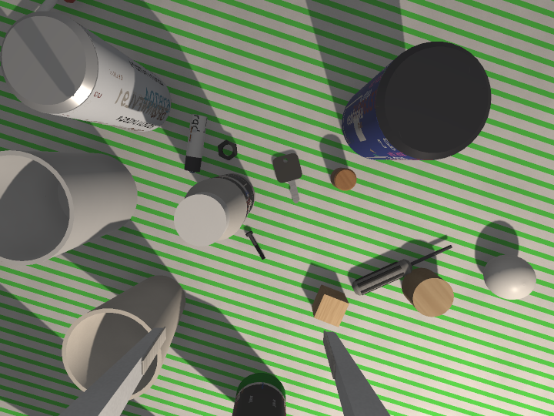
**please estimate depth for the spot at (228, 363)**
Around 35.1 cm

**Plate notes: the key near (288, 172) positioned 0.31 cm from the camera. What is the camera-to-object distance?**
Roughly 32 cm. The 0.31 cm figure must have the wrong number or unit.

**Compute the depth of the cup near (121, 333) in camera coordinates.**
Around 30.5 cm

